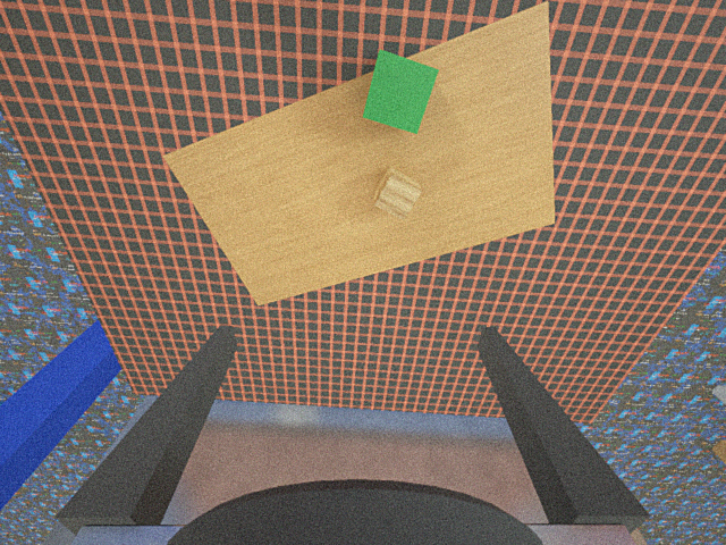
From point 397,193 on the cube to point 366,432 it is 517 mm.
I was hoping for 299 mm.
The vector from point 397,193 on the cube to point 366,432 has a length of 517 mm.
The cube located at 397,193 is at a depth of 368 mm.
